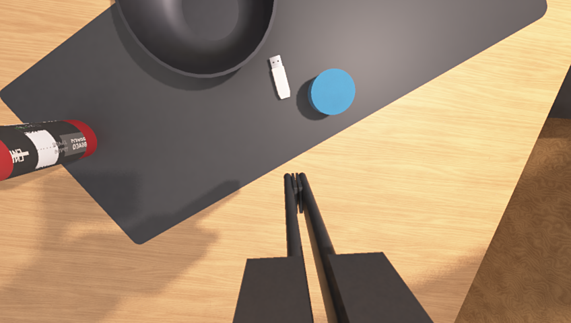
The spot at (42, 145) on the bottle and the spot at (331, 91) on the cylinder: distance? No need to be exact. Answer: around 11 in
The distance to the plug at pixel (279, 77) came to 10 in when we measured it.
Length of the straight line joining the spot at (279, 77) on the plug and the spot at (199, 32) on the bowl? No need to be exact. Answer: around 4 in
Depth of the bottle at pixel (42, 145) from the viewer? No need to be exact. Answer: around 9 in
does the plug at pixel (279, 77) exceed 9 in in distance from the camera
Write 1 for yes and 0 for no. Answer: 1
